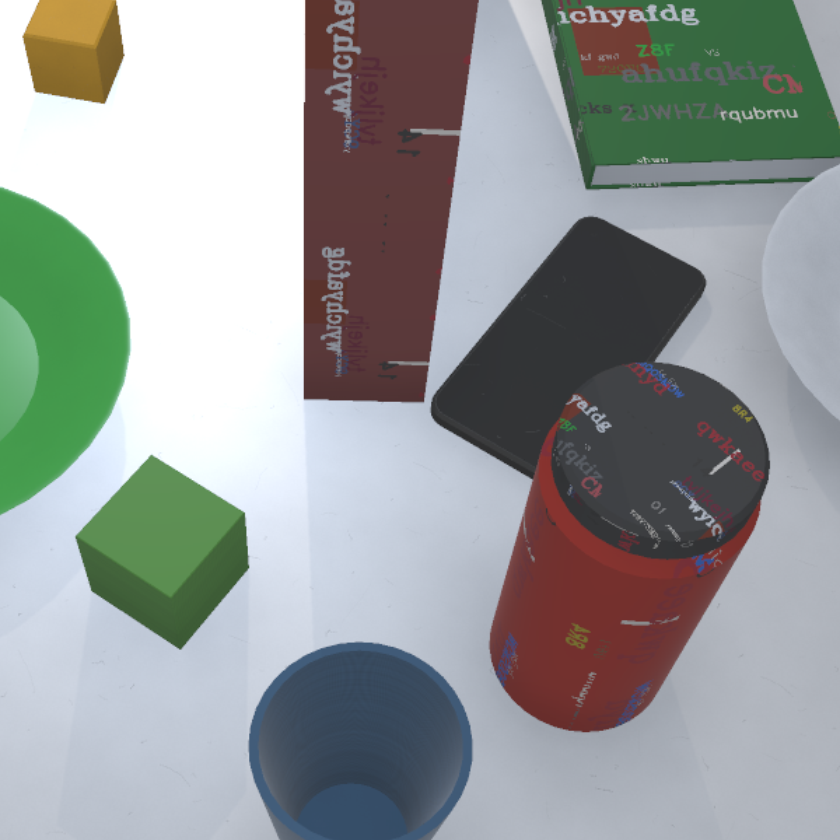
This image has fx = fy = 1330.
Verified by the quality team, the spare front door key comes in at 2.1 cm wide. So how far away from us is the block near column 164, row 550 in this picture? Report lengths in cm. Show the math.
Physical span ≈ 6.0 cm
Edge pixels: (108, 501), (223, 597)
Apparent span = √((223 − 108)² + (597 − 501)²) = 150 px
Distance from the camera = focal length × physical span / apparent span = 1330 × 6.0 / 150 = 53.2 cm
